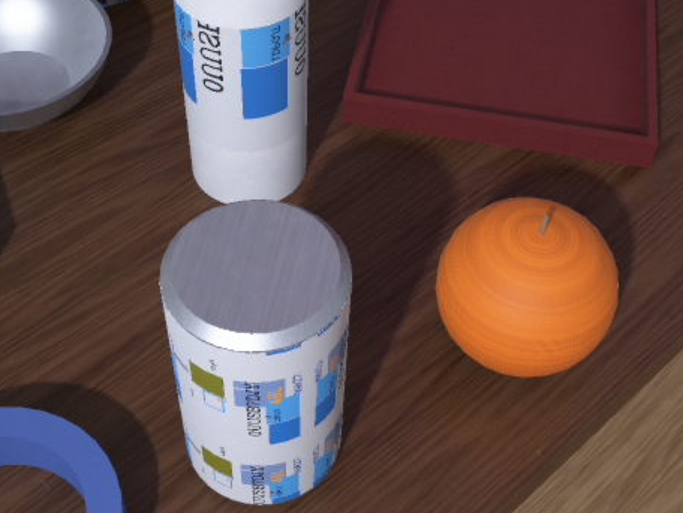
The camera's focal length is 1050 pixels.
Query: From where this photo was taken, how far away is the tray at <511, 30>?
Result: About 24.7 in.
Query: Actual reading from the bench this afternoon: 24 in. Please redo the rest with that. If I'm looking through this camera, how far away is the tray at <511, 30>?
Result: That's given as 24 in.
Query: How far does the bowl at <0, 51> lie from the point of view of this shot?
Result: That's 22.8 in.
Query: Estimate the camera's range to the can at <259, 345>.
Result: That's 13.1 in.
